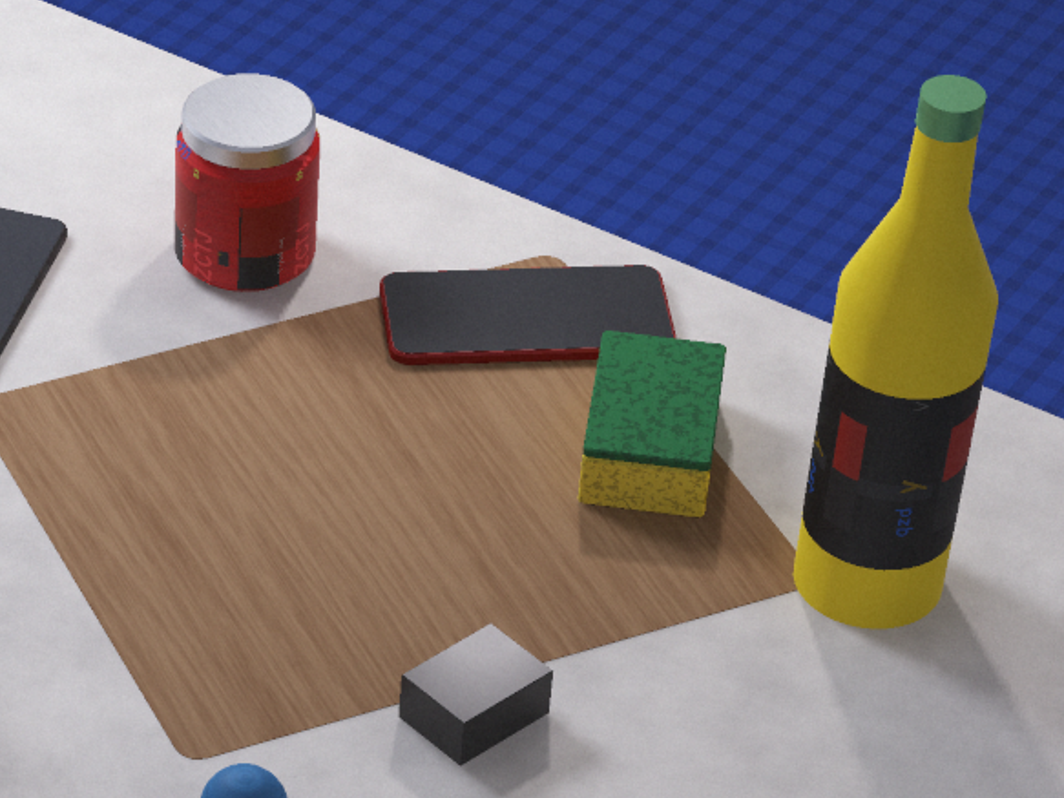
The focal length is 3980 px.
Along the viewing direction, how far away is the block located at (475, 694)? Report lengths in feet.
6.4 feet
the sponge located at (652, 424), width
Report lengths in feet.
0.2 feet
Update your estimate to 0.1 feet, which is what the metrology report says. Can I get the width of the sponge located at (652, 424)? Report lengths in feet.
0.1 feet
